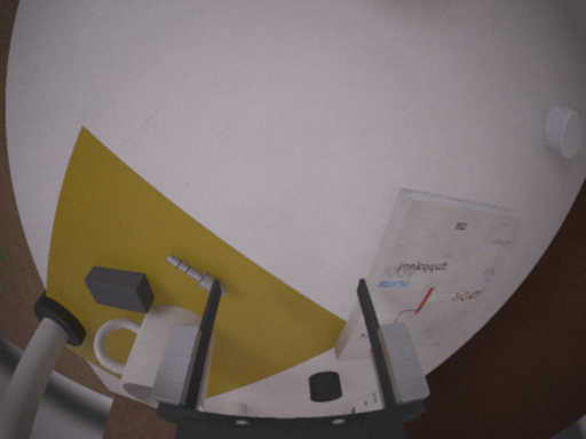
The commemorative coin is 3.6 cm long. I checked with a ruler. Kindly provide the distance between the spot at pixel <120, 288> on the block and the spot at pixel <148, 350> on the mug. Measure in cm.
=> ~5.5 cm
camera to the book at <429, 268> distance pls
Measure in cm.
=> ~16.9 cm
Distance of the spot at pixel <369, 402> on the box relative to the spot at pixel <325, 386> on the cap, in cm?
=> ~17.2 cm
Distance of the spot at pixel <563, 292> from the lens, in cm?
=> ~20.5 cm
